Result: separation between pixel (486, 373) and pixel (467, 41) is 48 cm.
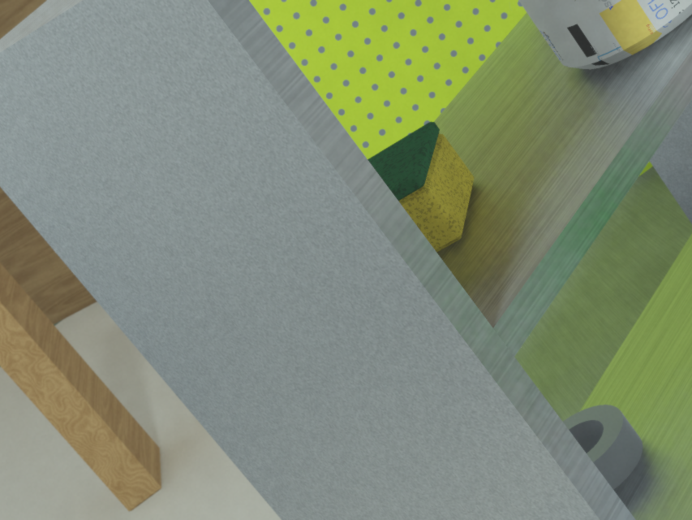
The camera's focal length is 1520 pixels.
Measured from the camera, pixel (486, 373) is 48 cm away.
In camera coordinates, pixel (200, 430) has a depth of 293 cm.
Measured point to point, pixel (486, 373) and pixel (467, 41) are 48 cm apart.
